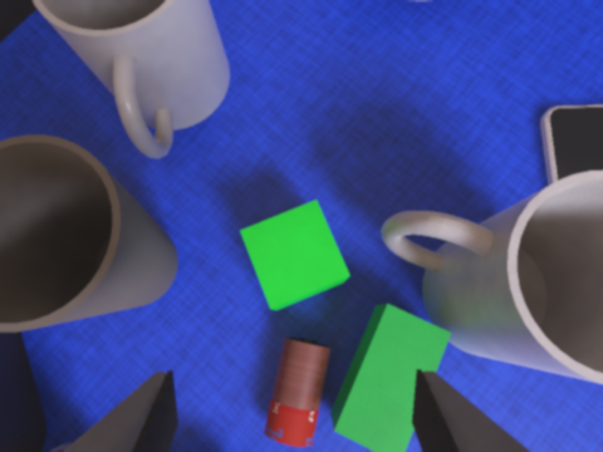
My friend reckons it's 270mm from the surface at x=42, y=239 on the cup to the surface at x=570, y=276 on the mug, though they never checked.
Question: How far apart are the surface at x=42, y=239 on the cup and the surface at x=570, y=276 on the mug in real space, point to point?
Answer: 267mm.

